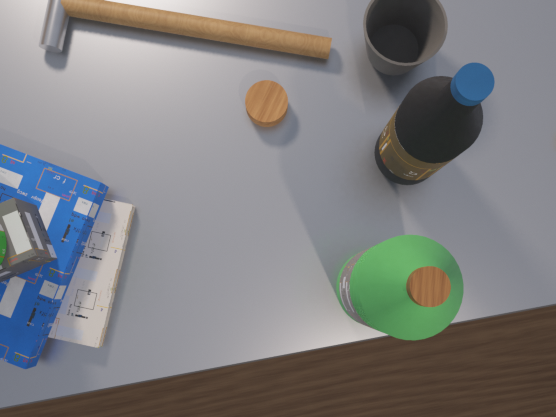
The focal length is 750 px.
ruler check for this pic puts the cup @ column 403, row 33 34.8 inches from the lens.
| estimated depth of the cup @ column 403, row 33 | 34.8 inches. |
